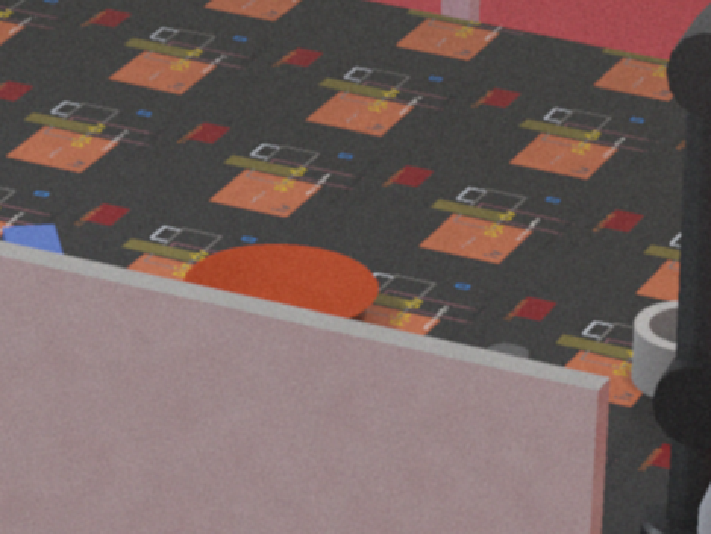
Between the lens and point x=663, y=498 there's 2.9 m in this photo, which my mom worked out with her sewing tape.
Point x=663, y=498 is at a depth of 2.9 m.
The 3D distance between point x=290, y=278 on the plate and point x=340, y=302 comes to 0.05 m.
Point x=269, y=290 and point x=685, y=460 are 0.44 m apart.
